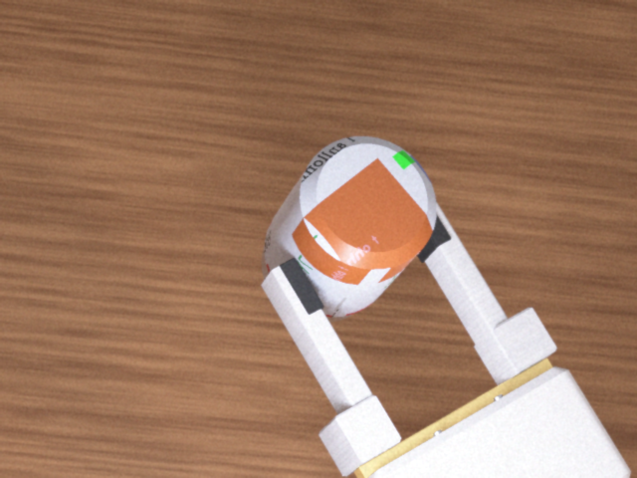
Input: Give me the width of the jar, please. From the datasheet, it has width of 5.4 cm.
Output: 5.4 cm
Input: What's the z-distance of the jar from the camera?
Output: 72.8 cm
